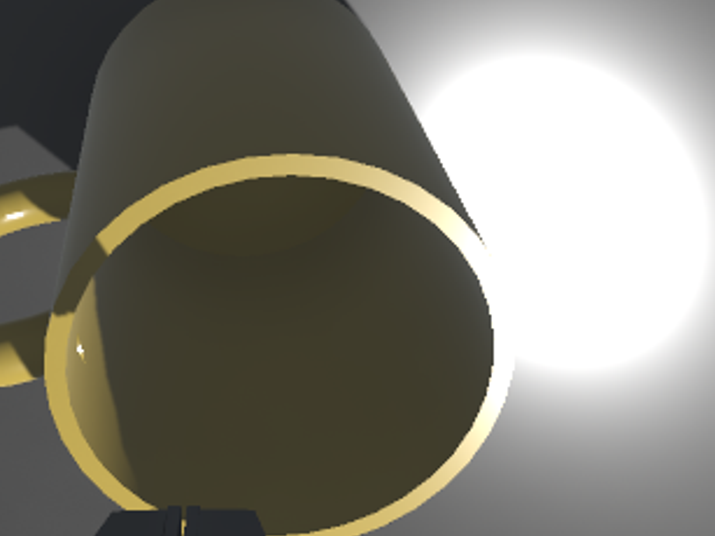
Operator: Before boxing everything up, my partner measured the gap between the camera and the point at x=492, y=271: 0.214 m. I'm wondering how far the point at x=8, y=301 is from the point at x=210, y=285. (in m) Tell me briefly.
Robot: 0.071 m
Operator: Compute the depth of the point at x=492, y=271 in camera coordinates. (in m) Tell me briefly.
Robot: According to the information above, 0.214 m.
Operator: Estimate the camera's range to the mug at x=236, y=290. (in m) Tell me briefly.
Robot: Depth: 0.326 m.
